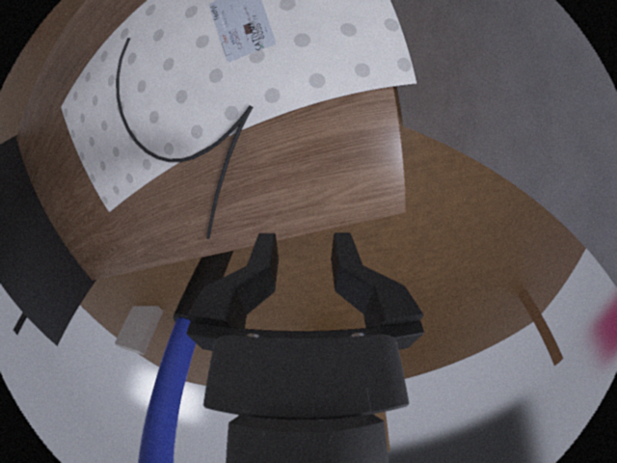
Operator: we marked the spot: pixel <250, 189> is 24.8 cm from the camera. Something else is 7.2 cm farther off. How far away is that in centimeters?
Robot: 32 cm
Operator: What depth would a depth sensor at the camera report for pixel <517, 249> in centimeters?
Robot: 113.4 cm
